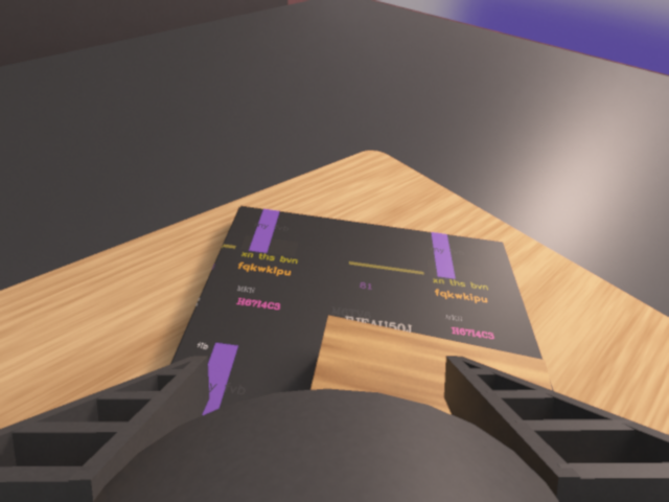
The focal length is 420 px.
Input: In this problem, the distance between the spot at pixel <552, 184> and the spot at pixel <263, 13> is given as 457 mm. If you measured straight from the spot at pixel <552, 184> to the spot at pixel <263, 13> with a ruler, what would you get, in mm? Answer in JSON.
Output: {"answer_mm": 457}
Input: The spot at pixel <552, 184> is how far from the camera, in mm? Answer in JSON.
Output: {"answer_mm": 302}
